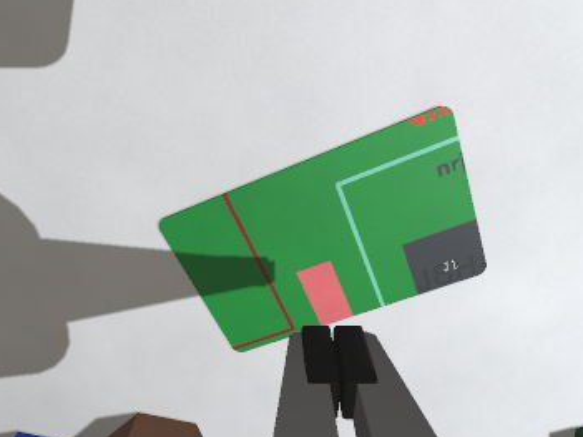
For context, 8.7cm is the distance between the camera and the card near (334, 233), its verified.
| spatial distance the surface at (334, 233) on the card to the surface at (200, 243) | 3.1cm. |
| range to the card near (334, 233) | 8.7cm. |
